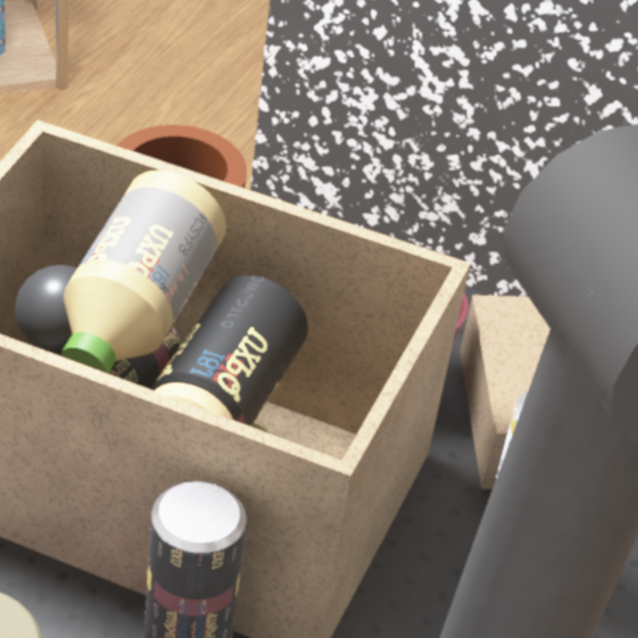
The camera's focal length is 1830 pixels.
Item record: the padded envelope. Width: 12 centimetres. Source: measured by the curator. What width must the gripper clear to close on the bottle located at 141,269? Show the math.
Depth: about 110.3 cm
Endpoints: (91, 247), (184, 303)
Apparent size = sqrt((184 - 91)^2 + (303 - 247)^2) = 109 px
Real size = depth * apparent size / focal length = 110.3 * 109 / 1830 = 6.6 cm
